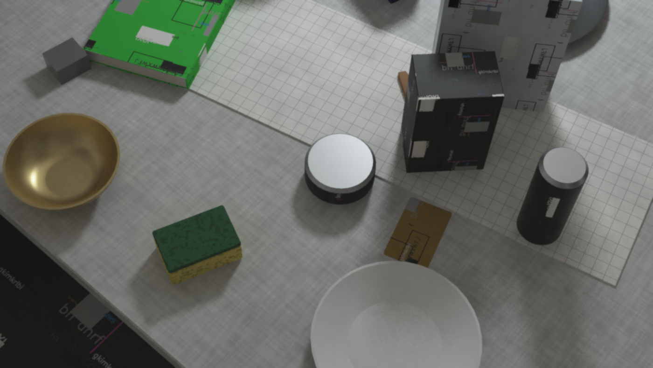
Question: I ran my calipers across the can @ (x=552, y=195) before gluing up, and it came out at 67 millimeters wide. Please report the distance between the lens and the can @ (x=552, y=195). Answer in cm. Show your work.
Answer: Physical span ≈ 6.7 cm, as given
Edge pixels: (528, 186), (573, 205)
Span in pixels = √((573 - 528)² + (205 - 186)²) = 49 px
Focal length ≈ 950 px
Distance = focal length · physical span / span in pixels = 950 · 6.7 / 49 = 129.9 cm
